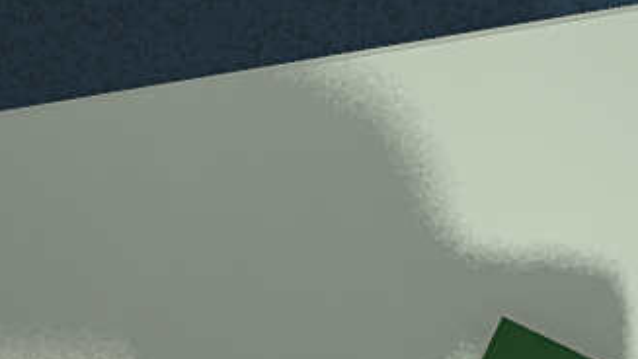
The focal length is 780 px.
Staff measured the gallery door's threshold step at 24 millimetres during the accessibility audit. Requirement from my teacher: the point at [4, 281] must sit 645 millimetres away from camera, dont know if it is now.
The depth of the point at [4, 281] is 225 millimetres.
